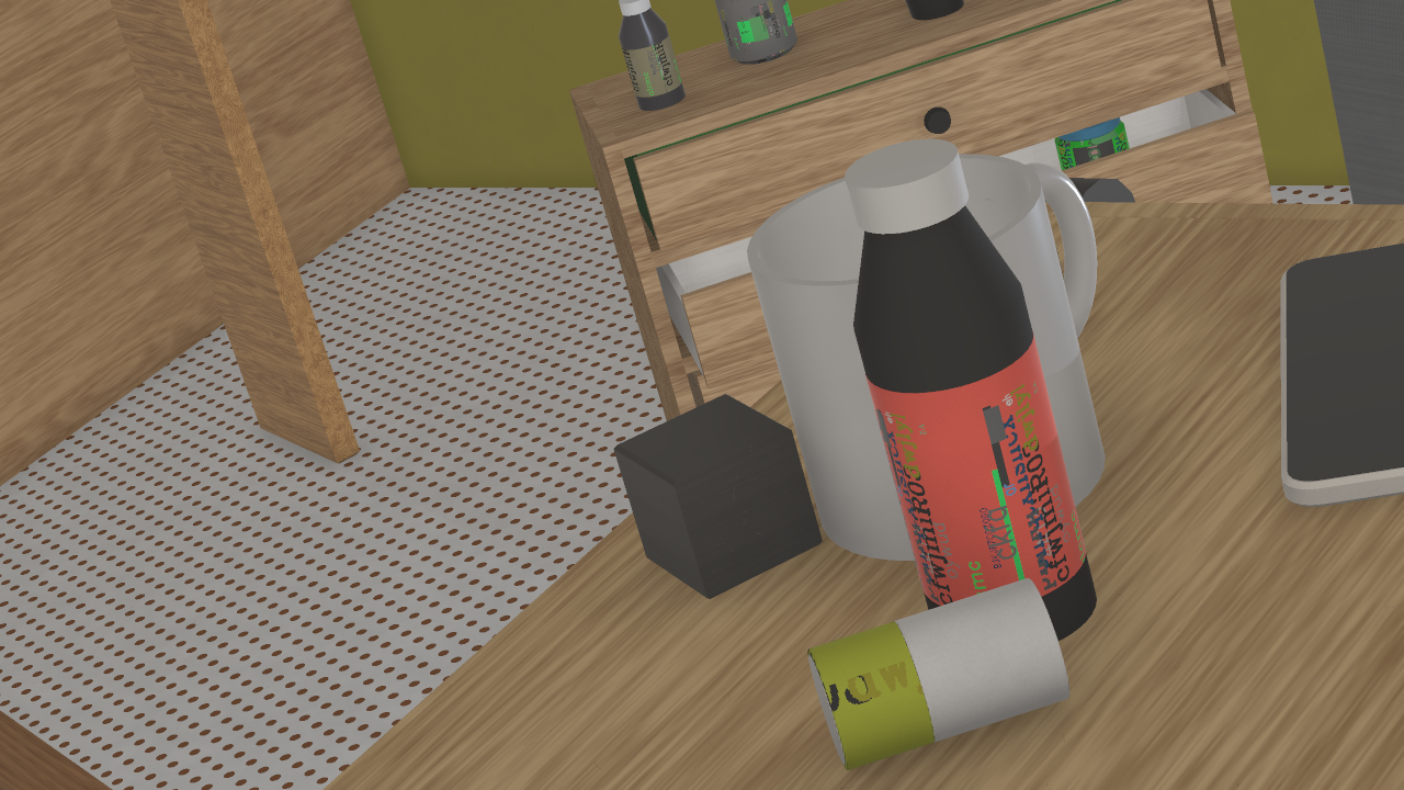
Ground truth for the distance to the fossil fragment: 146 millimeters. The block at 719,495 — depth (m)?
0.957
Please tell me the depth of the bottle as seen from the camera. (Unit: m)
0.858
